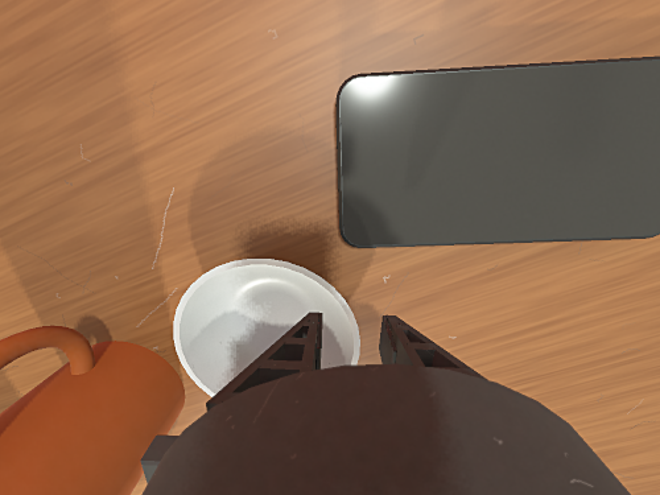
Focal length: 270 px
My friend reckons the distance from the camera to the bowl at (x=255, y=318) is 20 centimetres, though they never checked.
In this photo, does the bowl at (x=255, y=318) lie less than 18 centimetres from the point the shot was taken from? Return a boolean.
true

